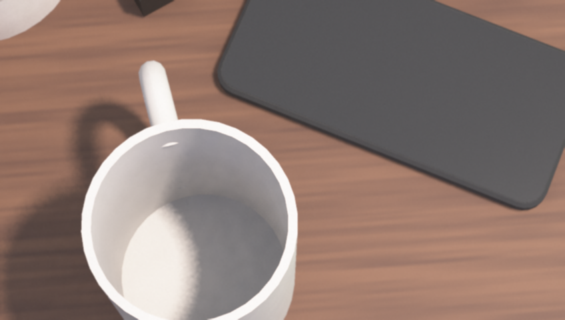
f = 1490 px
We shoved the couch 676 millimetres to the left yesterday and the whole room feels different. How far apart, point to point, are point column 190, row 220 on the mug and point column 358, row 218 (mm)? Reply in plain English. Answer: About 69 millimetres.
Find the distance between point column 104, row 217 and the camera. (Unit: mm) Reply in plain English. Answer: Depth: 537 millimetres.
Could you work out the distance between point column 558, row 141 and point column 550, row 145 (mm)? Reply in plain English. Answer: About 4 millimetres.
